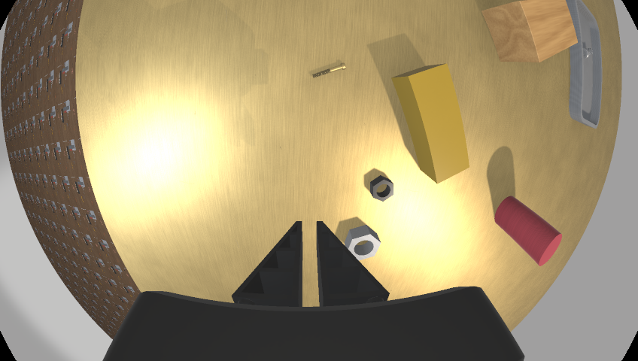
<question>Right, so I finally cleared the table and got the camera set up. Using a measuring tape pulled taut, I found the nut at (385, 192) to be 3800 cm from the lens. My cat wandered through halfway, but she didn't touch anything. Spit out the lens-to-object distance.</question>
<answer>It looks closer to 16.3 cm, so I'd double-check that 3800 cm.</answer>
